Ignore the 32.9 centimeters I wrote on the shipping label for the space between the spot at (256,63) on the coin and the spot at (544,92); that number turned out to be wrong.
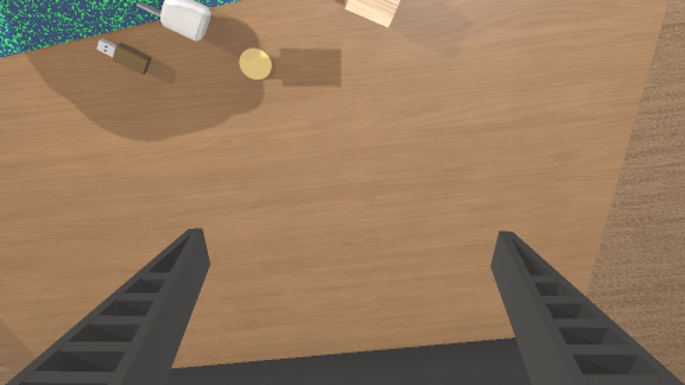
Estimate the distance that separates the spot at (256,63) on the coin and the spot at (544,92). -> 23.5 centimeters.
